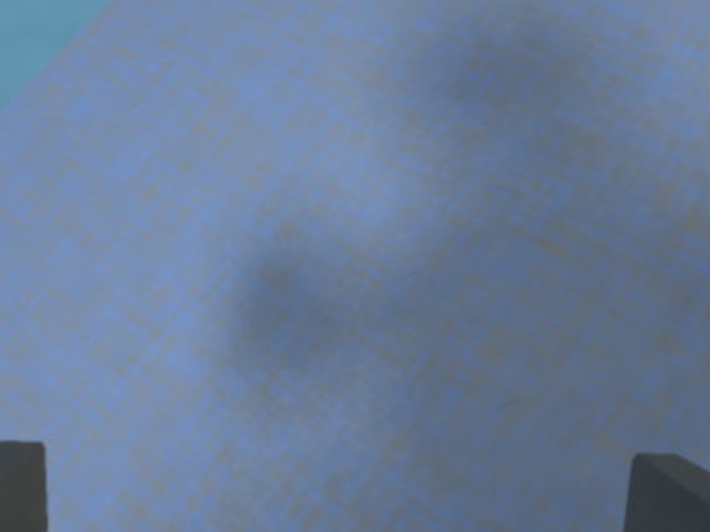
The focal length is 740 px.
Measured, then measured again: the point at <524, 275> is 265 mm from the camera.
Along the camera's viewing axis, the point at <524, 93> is 300 mm out.
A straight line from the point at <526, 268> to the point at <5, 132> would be 238 mm long.
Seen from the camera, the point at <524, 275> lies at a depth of 265 mm.
